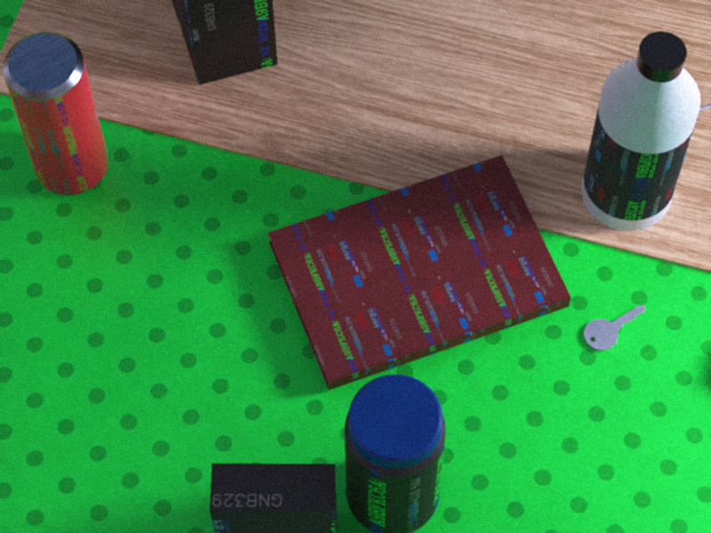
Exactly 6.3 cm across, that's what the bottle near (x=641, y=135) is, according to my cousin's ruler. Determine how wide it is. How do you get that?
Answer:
True span ≈ 6.3 cm (given)
No estimate is needed, so the answer is 6.3 cm.
